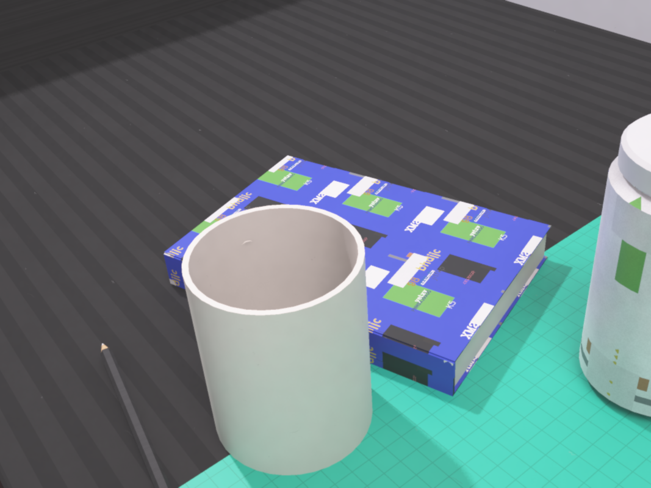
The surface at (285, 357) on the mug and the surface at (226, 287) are 3 inches apart.
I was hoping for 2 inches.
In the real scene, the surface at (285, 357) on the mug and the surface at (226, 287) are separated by 3 inches, point to point.
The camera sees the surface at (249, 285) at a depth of 17 inches.
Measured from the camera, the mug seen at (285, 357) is 14 inches away.
